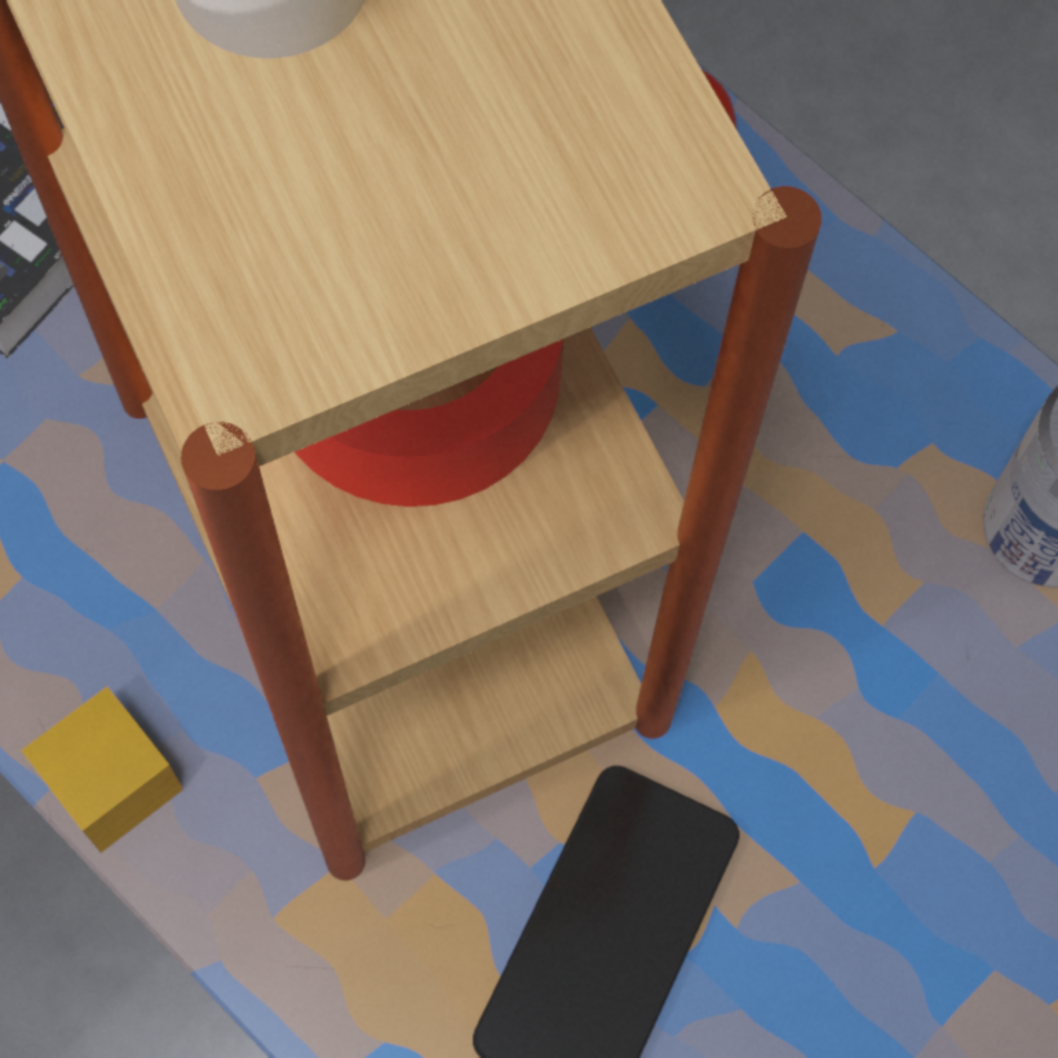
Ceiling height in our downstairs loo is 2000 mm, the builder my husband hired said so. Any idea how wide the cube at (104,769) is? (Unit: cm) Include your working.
Distance from the camera: about 94.9 cm
Edges: (61, 801), (146, 736)
Apparent size = sqrt((146 - 61)^2 + (801 - 736)^2) = 107 px
Focal length: about 2090 px
True size = distance from the camera * apparent size / focal length = 94.9 * 107 / 2090 = 4.9 cm
